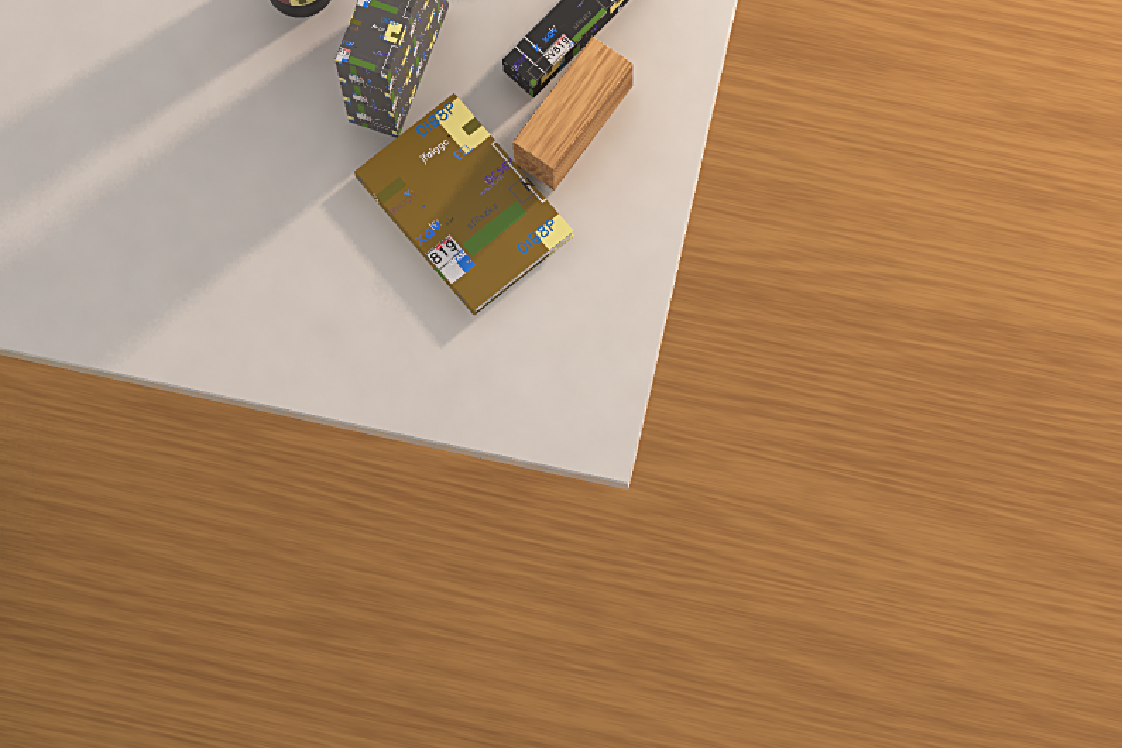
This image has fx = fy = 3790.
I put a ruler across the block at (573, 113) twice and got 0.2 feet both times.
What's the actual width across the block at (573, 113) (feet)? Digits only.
0.2
